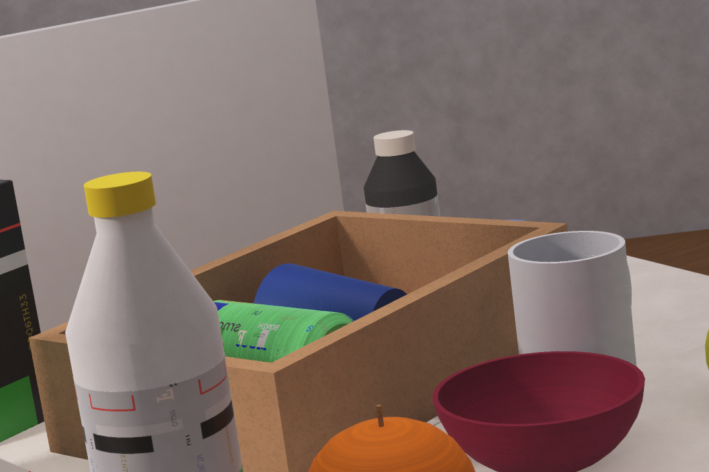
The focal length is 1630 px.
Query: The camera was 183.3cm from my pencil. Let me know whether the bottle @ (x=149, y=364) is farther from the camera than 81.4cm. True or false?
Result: false
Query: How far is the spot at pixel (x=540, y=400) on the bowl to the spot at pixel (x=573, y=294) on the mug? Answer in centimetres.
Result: From the spot at pixel (x=540, y=400) on the bowl to the spot at pixel (x=573, y=294) on the mug it is 6.4cm.
